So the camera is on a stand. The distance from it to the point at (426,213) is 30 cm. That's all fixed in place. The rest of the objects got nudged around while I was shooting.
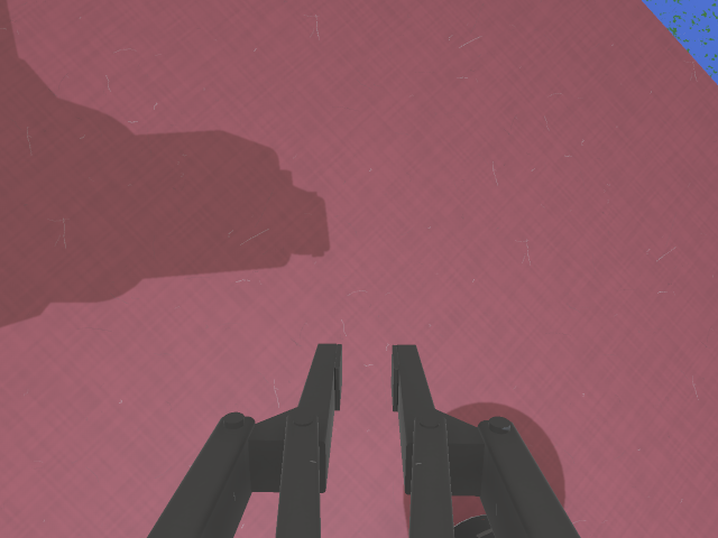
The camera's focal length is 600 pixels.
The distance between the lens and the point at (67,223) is 26.2 cm.
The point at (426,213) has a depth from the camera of 30 cm.
